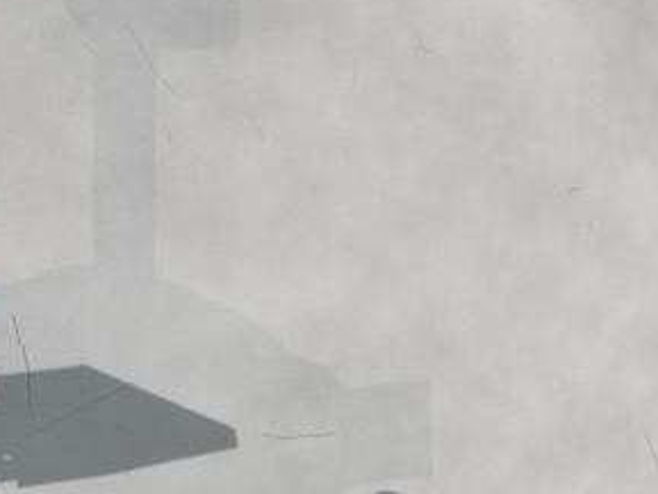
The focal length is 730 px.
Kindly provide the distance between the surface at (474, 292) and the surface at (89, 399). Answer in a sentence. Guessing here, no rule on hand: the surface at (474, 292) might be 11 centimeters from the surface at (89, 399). The straight-line distance between the surface at (474, 292) and the surface at (89, 399) is 12.8 centimeters.
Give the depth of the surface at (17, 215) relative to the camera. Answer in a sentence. Along the camera's viewing axis, the surface at (17, 215) is 22 centimeters out.
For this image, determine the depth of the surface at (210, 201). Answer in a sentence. The distance from the camera to the surface at (210, 201) is 23.2 centimeters.
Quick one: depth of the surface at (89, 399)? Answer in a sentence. Along the camera's viewing axis, the surface at (89, 399) is 21.9 centimeters out.
